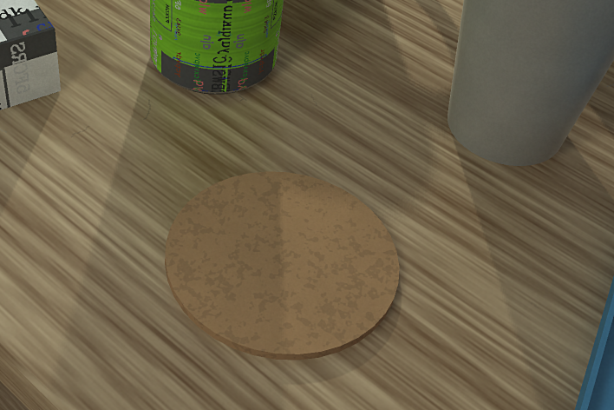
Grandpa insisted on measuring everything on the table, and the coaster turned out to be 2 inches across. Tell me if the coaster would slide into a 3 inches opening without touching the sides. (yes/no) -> yes
